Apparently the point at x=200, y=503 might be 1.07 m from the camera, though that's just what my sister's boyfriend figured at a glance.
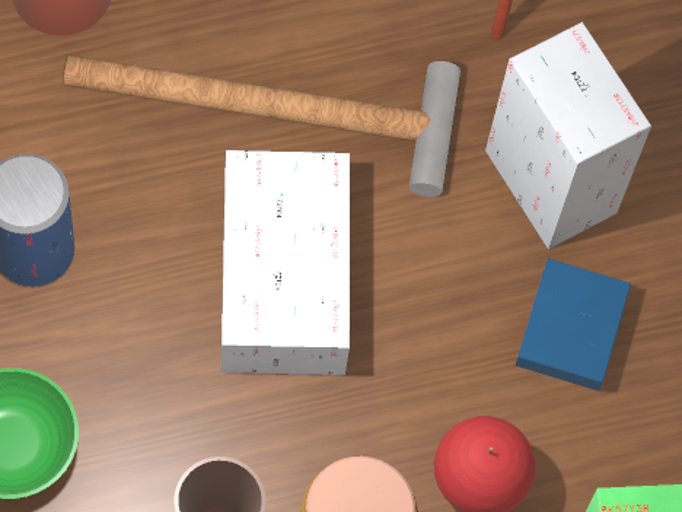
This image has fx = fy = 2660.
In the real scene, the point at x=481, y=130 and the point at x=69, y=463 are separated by 0.45 m, point to point.
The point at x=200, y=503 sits 2.04 m from the camera.
